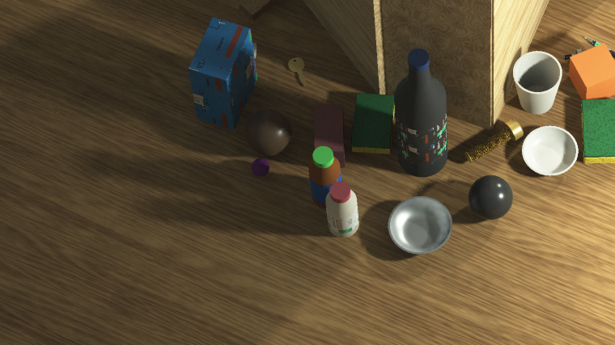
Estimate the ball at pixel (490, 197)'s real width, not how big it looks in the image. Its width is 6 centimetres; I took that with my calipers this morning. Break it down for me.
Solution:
Physical size = 6.0 cm (your figure)
Answer: 6.0 cm
